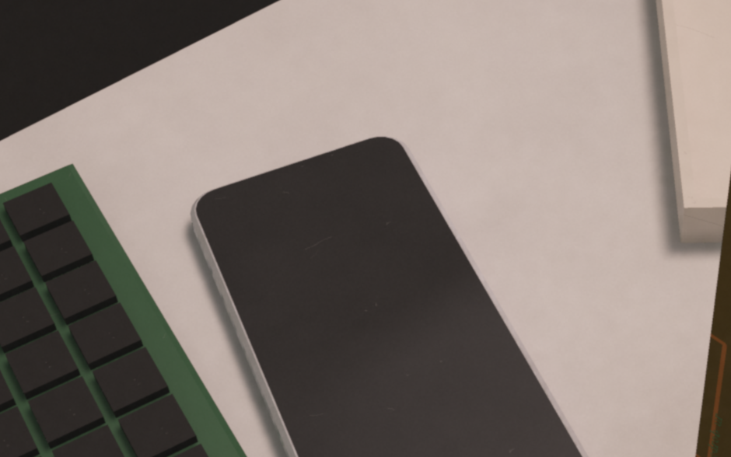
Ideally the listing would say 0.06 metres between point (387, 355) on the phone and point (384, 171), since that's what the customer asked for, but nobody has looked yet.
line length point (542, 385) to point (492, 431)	0.02 metres.
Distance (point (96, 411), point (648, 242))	0.17 metres.
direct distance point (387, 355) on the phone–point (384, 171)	0.07 metres.
